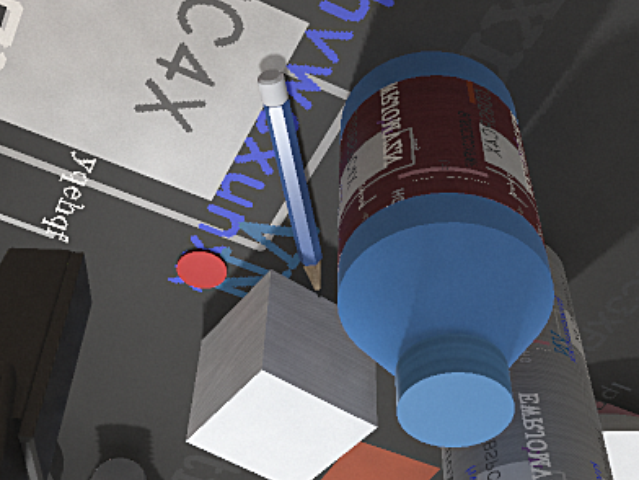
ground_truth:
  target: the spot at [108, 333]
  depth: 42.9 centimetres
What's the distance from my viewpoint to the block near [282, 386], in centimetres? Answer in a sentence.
The depth at the block near [282, 386] is 36.7 centimetres.
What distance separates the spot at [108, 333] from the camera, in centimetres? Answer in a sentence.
Measured from the camera, the spot at [108, 333] is 42.9 centimetres away.
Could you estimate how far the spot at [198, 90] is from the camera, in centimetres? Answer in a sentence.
The distance from the camera to the spot at [198, 90] is 34.6 centimetres.
